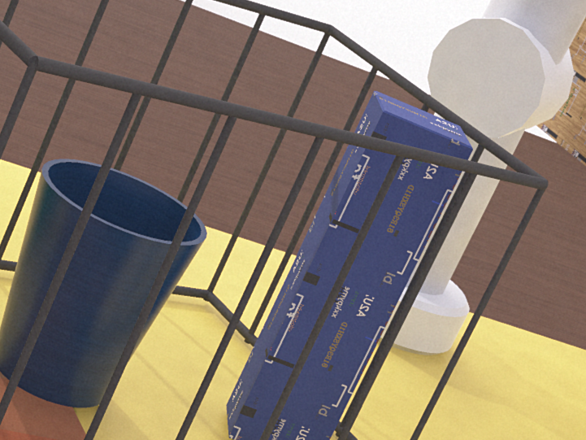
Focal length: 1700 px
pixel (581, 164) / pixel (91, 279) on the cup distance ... 514 cm
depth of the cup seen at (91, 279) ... 76.8 cm
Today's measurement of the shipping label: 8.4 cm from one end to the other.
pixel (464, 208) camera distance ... 106.8 cm
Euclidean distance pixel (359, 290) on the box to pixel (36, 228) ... 15.8 cm
